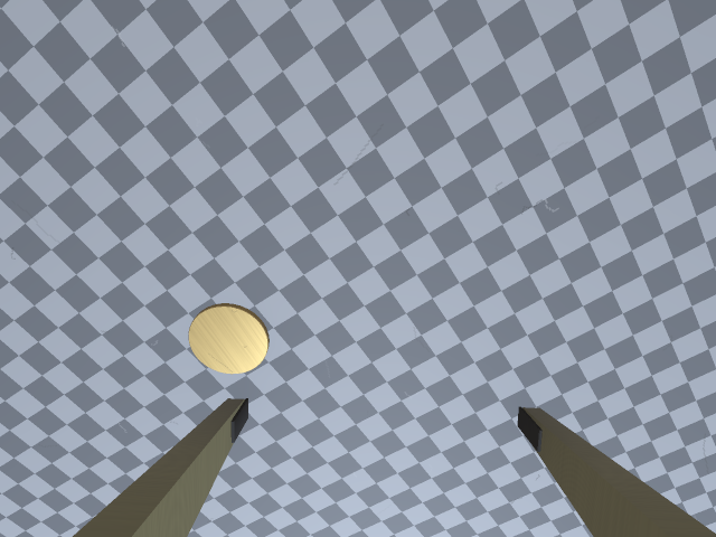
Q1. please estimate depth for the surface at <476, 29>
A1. ~0.092 m

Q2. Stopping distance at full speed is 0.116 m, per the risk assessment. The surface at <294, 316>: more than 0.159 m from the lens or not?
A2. No

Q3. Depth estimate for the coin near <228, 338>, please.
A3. ~0.121 m

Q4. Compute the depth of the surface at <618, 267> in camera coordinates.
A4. ~0.115 m

